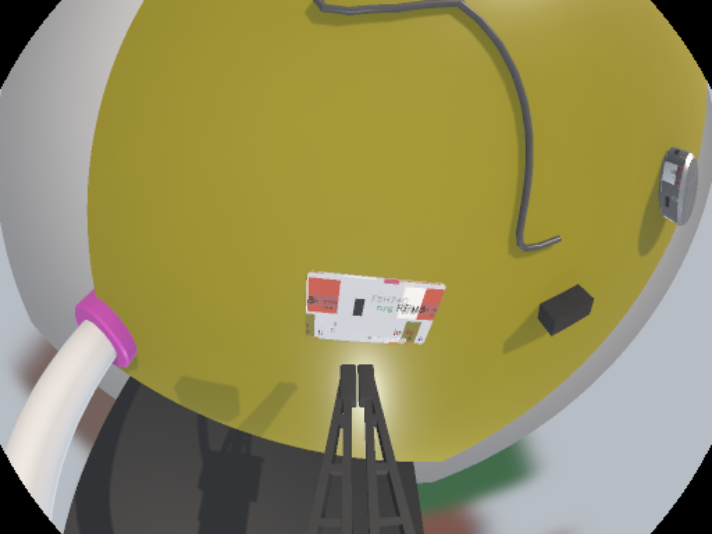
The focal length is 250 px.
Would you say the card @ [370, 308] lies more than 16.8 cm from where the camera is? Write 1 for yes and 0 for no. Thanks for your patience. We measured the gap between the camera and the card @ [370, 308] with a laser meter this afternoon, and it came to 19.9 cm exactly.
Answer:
1
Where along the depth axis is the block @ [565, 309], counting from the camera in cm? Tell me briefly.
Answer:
Depth: 18.6 cm.
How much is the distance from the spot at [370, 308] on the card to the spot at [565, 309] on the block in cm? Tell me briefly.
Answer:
Straight line: 20.2 cm.
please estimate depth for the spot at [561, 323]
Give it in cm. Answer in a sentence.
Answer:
That's 18.5 cm.
